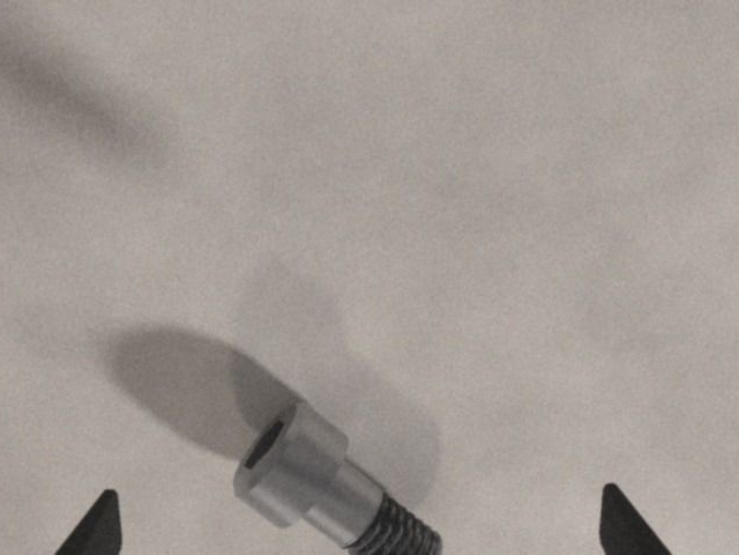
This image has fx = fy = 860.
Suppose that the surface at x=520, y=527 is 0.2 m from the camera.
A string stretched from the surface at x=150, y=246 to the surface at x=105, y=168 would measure 0.018 m.
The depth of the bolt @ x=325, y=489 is 0.172 m.
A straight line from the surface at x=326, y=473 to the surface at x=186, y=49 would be 0.088 m long.
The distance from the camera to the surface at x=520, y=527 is 0.2 m.
